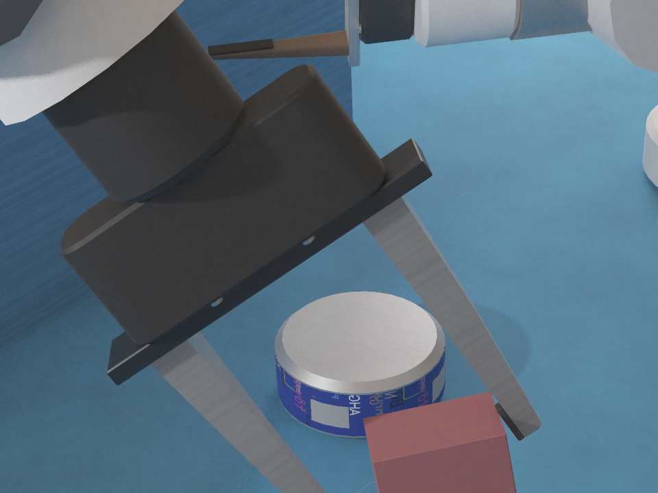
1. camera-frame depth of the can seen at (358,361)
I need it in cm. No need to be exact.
68 centimeters
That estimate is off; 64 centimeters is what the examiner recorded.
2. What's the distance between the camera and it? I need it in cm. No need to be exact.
64 centimeters
